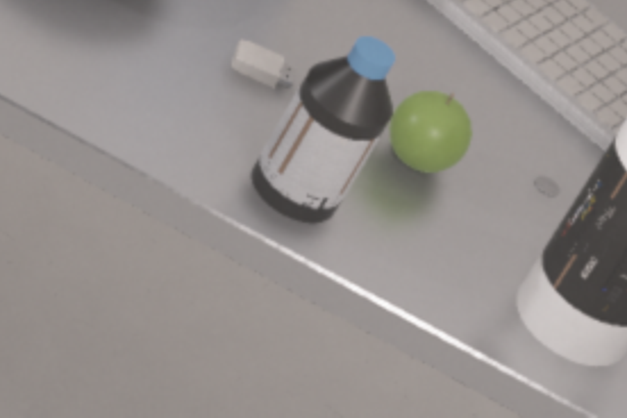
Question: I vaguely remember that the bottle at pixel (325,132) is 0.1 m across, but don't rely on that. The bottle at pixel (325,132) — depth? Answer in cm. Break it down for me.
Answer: Physical size ≈ 6.4 cm
Edge pixels: (291, 104), (372, 151)
Size in pixels = √((372 - 291)² + (151 - 104)²) = 94 px
Focal length ≈ 4580 px
Depth = focal length · physical size / size in pixels = 4580 · 6.4 / 94 = 311.8 cm
